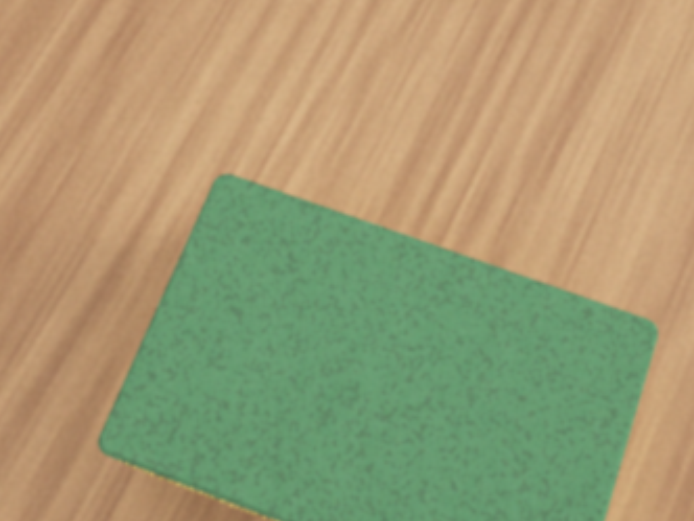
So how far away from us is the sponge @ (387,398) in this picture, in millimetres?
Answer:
161
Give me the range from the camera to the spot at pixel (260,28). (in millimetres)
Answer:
218
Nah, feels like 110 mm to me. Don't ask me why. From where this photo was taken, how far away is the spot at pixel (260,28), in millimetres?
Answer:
218
